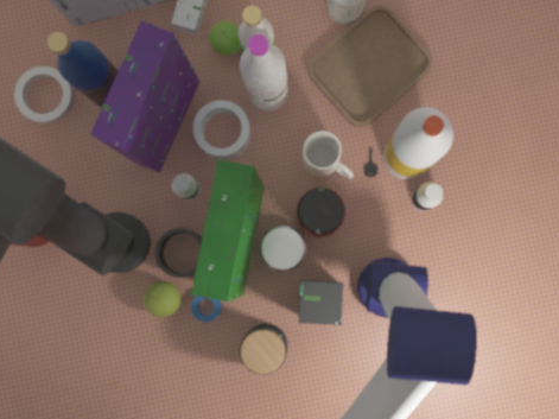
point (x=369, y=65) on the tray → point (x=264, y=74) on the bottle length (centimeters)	29.6
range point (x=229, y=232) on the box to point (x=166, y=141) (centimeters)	33.4
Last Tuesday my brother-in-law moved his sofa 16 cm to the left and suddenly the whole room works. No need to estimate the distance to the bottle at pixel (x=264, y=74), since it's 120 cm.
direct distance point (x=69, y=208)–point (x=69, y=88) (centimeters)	52.4
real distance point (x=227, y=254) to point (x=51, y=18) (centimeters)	64.5
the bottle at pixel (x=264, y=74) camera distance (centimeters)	120
